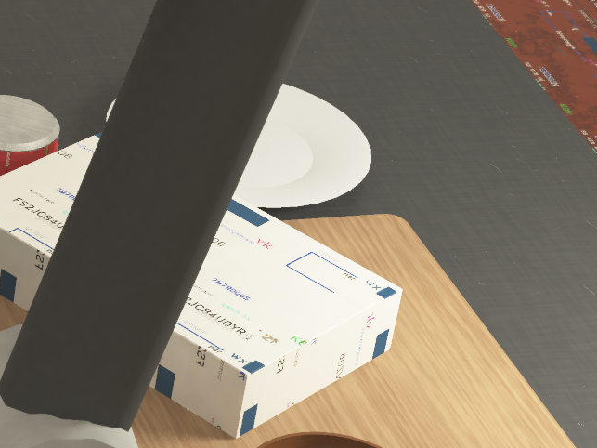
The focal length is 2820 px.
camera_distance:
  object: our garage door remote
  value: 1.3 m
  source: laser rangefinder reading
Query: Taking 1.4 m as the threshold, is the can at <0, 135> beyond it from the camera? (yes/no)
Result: Yes
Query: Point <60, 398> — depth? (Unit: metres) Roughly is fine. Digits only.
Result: 1.6
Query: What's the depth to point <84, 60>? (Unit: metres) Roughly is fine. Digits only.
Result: 2.4
